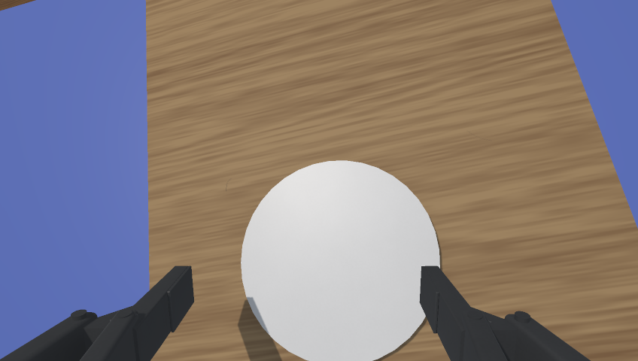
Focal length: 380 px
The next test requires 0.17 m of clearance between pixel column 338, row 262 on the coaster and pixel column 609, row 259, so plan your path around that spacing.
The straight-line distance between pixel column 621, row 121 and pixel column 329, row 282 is 0.17 m.
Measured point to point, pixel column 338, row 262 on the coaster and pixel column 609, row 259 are 0.13 m apart.
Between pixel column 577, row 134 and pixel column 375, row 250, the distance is 0.12 m.
